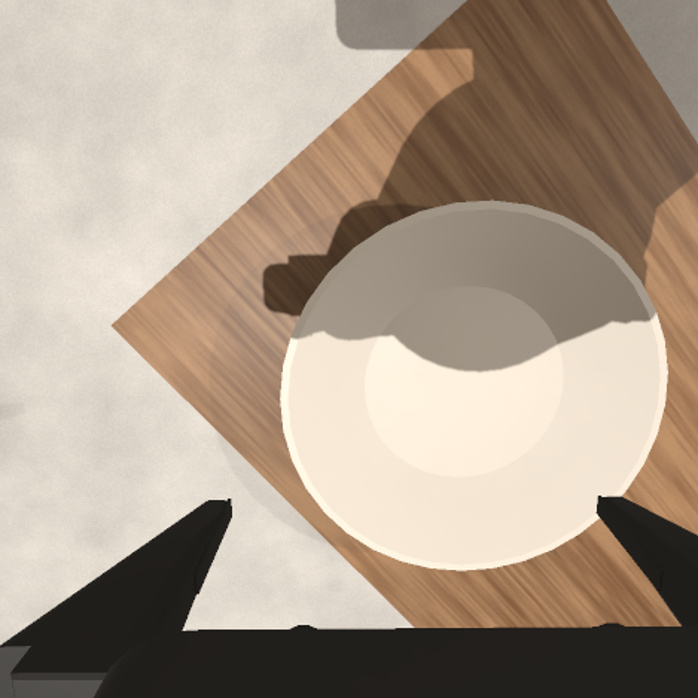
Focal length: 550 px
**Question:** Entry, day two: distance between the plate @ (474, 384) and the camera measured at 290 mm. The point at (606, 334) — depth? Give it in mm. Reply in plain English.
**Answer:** 272 mm from the camera.

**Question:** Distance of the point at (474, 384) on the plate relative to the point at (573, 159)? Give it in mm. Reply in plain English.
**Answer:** 122 mm

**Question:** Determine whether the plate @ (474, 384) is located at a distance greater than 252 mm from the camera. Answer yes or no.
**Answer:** yes

